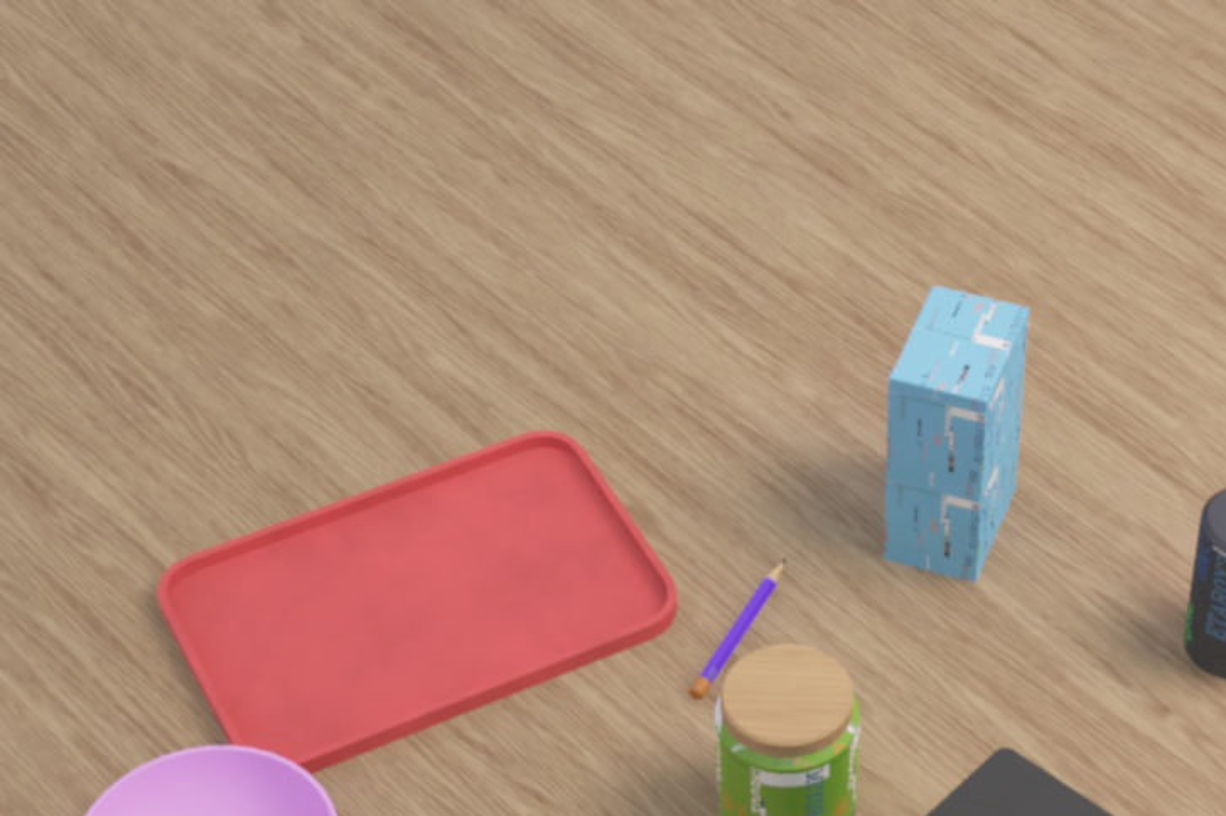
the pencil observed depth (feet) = 6.3
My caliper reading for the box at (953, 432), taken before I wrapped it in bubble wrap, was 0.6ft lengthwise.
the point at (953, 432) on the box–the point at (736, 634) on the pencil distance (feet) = 0.6
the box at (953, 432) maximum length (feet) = 0.6
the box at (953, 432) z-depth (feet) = 5.9
